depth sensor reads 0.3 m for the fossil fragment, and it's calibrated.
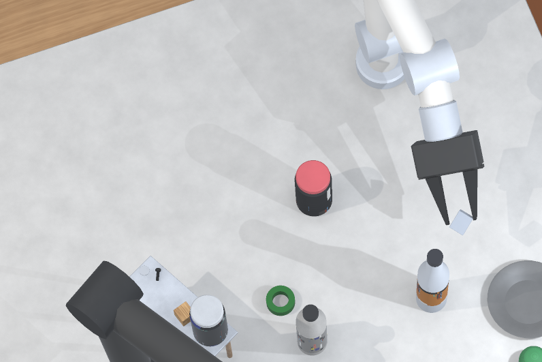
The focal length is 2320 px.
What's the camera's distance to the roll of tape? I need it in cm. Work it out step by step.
Physical span ~ 5.4 cm
Edge pixels: (266, 300), (294, 300)
Span in pixels = 294 - 266 = 28 px
Depth = focal length * physical span / span in pixels = 2320 * 5.4 / 28 = 447.4 cm
